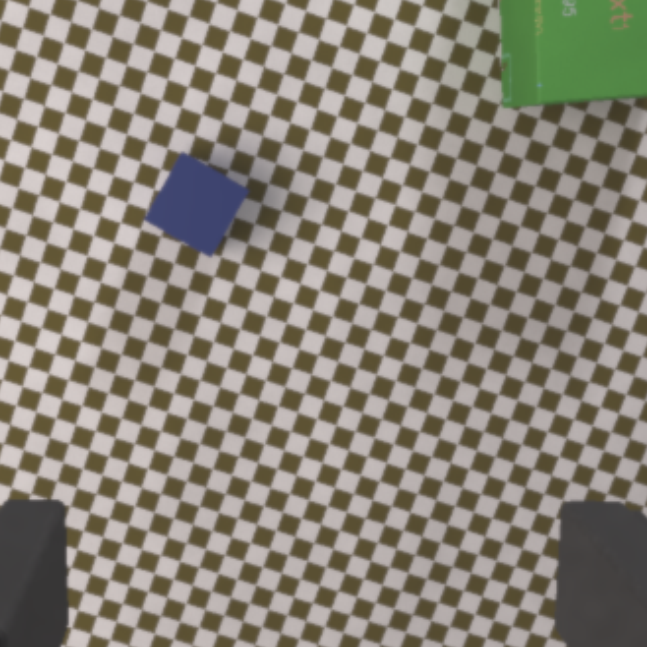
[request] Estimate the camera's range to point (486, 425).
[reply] It's roughly 0.423 m from the lens.
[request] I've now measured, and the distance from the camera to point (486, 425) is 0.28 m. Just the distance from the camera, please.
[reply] That's 0.28 m.
